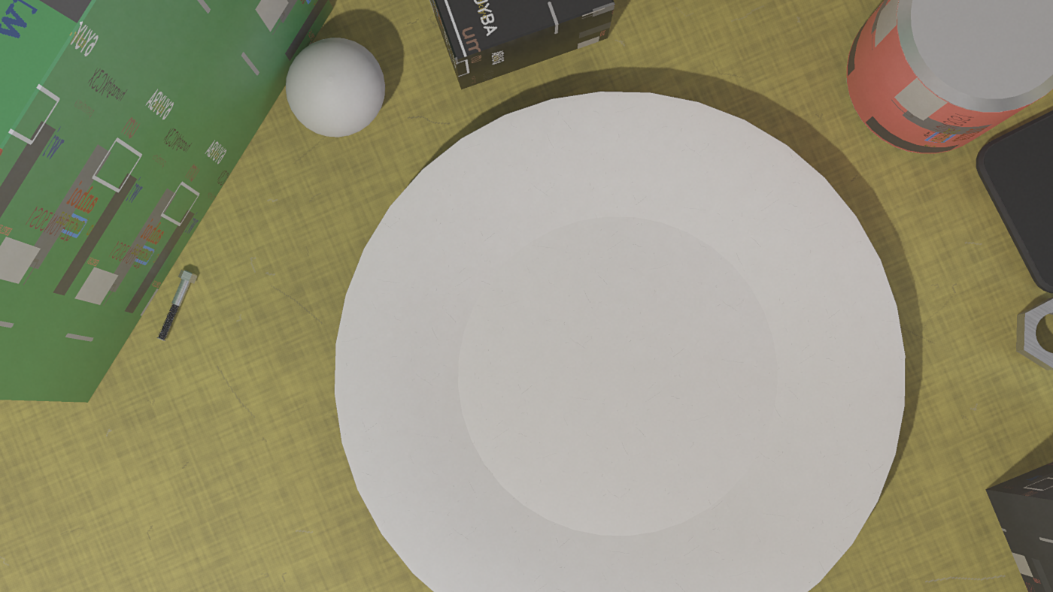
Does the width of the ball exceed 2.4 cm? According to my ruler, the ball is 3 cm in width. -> yes
